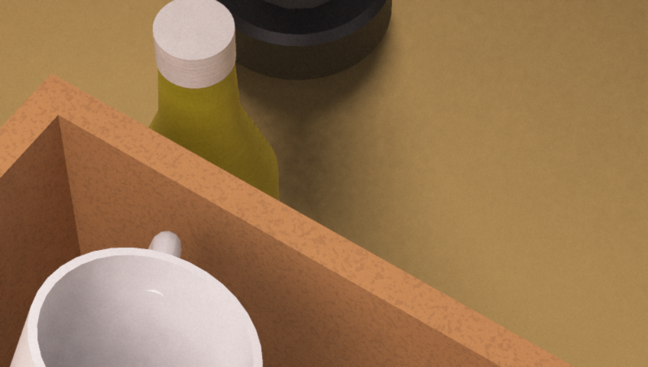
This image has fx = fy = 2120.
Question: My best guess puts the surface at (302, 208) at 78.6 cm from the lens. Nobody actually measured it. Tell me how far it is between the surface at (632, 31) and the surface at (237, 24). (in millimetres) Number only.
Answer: 202

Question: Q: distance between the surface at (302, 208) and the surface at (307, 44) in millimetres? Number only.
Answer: 81

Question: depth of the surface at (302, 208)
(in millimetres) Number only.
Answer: 1007

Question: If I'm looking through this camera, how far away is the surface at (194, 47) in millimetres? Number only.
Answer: 769

